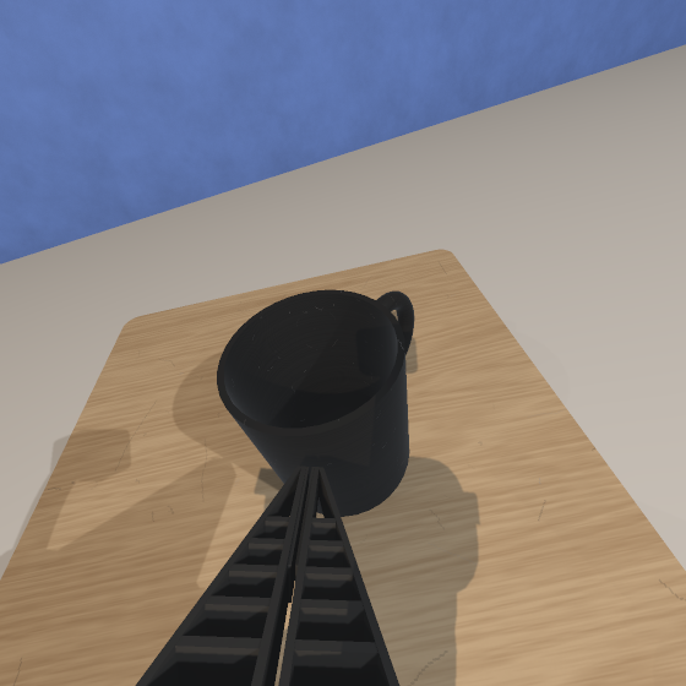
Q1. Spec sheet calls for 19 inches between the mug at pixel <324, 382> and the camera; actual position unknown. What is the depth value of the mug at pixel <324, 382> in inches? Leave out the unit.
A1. 8.4

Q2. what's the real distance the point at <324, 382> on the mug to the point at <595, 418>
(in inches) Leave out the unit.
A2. 6.3

